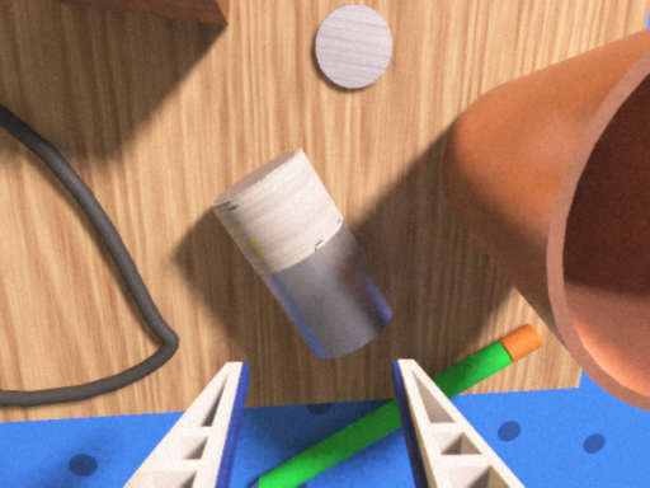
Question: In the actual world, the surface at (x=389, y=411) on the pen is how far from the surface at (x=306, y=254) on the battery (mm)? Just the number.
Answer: 86

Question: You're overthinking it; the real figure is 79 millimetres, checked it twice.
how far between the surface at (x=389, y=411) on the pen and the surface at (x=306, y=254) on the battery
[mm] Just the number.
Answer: 79

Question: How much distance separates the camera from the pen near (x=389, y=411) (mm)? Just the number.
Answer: 176

